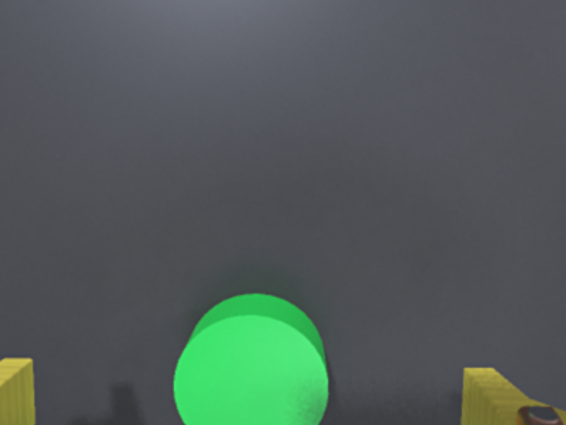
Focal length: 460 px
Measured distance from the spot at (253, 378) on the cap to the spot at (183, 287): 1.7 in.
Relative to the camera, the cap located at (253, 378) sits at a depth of 6.4 in.
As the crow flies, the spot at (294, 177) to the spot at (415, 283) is 2.4 in.
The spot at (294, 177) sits 6.7 in from the camera.
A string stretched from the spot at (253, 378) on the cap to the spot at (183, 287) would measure 1.7 in.
